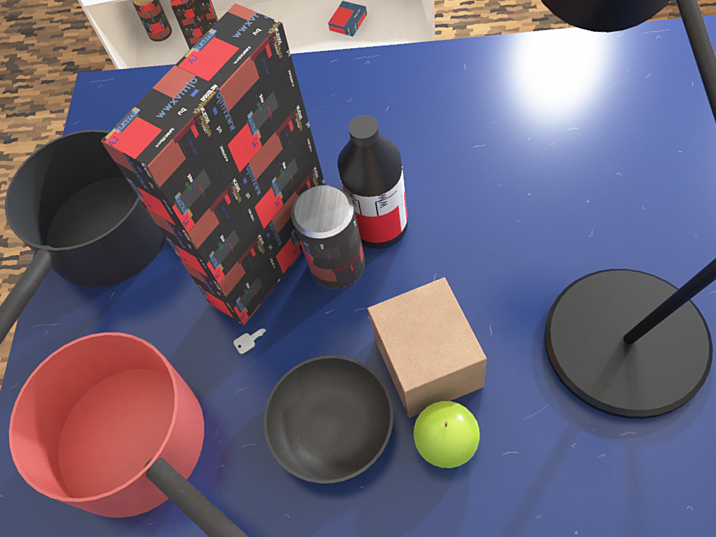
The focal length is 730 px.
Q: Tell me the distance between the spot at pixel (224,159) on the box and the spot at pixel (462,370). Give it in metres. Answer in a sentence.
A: The straight-line distance between the spot at pixel (224,159) on the box and the spot at pixel (462,370) is 0.299 m.
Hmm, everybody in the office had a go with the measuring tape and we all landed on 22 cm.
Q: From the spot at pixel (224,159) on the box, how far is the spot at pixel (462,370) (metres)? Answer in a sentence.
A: The direct distance between the spot at pixel (224,159) on the box and the spot at pixel (462,370) works out to 0.22 m.
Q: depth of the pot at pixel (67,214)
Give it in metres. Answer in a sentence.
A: The pot at pixel (67,214) sits 0.698 m from the camera.
